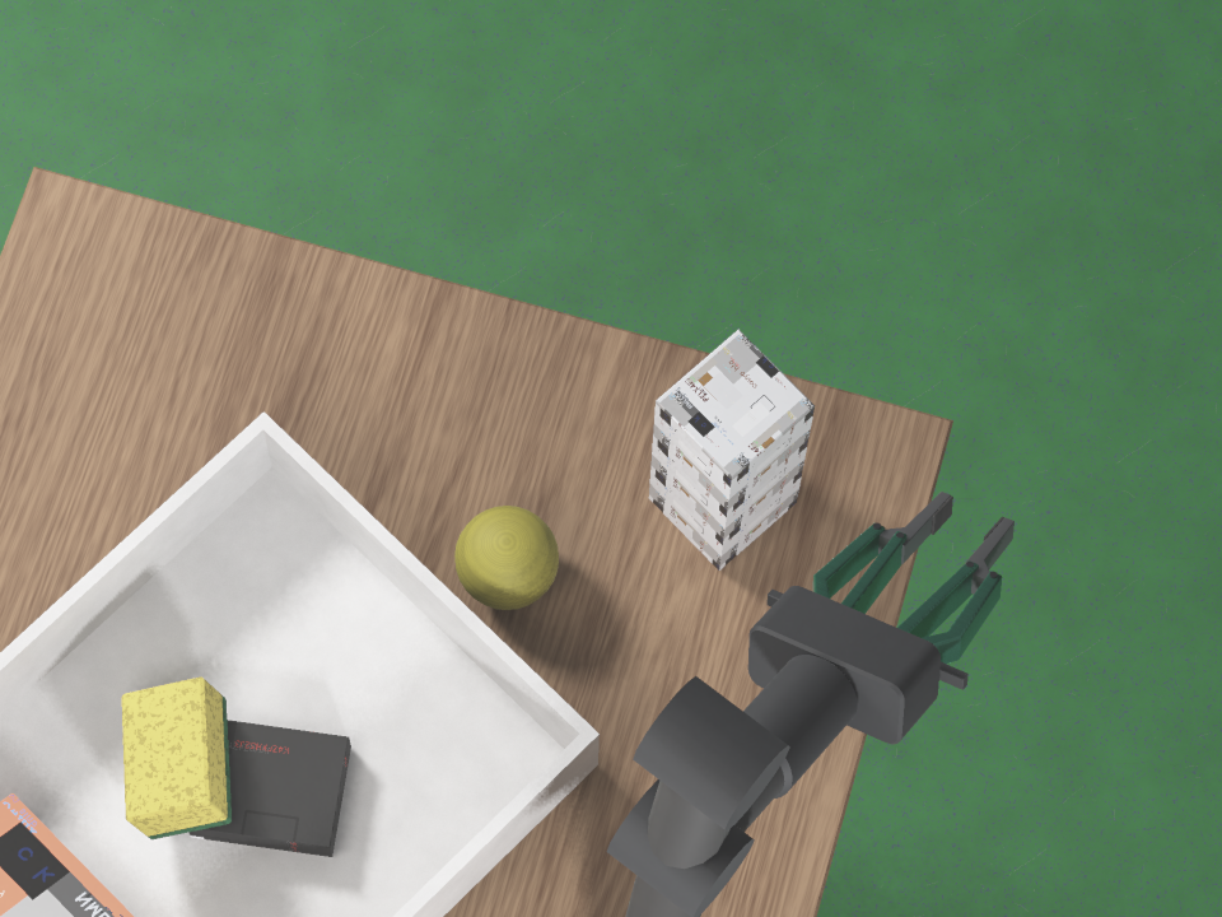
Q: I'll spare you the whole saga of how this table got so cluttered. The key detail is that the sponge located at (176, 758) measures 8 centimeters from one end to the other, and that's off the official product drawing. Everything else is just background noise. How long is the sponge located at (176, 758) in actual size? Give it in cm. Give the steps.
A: Real size: about 8.0 cm (your figure)
Answer: 8.0 cm
